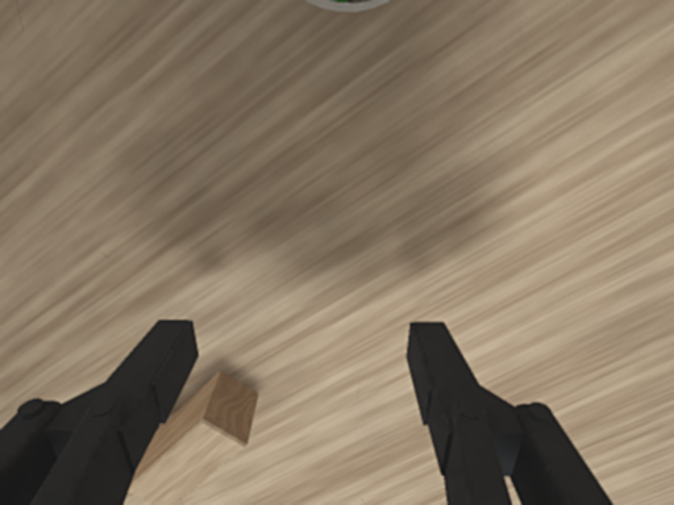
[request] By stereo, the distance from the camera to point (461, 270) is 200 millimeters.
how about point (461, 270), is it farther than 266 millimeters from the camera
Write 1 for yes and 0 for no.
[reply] 0
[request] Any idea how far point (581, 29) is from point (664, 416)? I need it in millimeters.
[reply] about 251 millimeters
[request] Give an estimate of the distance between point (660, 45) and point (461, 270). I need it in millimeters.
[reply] about 126 millimeters
